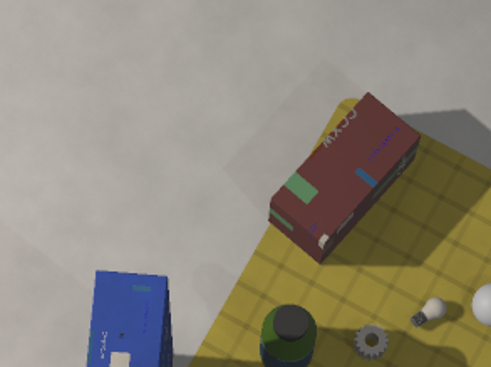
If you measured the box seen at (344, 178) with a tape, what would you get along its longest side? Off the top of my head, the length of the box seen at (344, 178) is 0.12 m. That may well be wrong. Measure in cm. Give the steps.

Distance ≈ 209.4 cm
Opposite edges: (290, 237), (398, 116)
Size in the image = √((398 − 290)² + (237 − 116)²) = 162 px
Focal length ≈ 2330 px
Real size = distance × size in the image / focal length = 209.4 × 162 / 2330 = 14.6 cm
